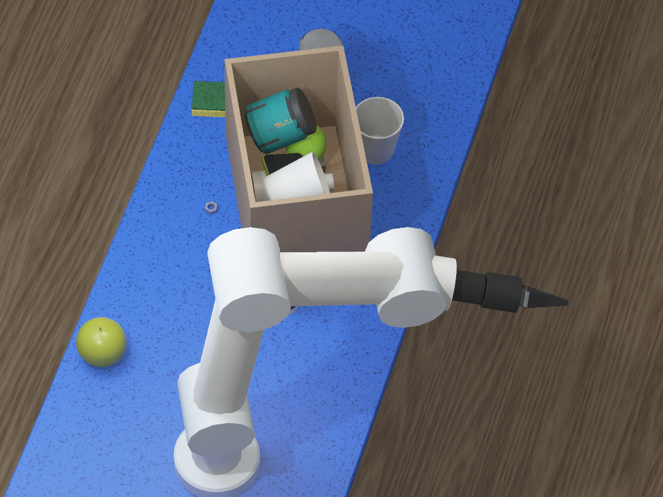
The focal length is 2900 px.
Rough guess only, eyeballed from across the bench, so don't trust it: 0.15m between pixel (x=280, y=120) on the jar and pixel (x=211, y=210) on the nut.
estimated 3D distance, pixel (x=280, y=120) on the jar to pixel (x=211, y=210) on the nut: 0.21m
